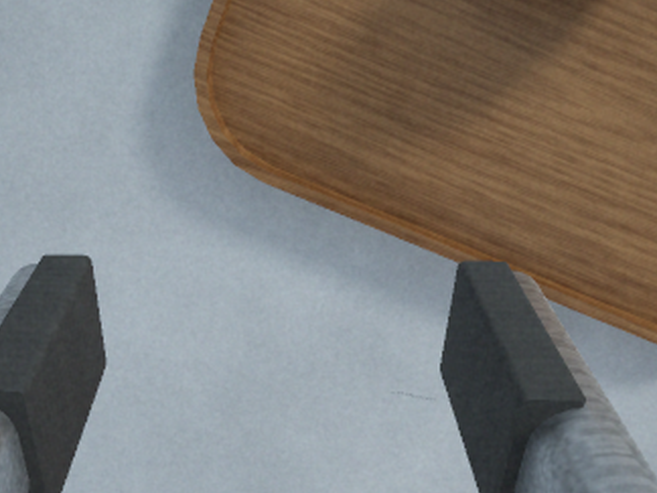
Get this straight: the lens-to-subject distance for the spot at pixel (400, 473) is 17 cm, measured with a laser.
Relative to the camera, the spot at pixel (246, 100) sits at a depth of 14 cm.
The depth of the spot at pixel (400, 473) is 17 cm.
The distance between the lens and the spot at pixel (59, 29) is 13 cm.
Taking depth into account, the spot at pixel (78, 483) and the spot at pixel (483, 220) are 13 cm apart.
